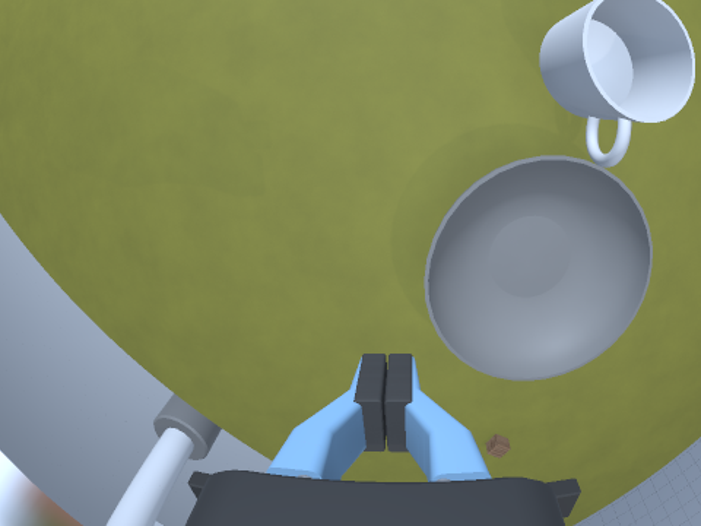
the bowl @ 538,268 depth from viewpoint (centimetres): 30.9
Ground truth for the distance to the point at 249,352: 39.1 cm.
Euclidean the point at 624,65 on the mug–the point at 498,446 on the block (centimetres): 40.1
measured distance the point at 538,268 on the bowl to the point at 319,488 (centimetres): 28.7
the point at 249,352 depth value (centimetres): 39.1
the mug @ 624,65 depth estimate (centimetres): 22.3
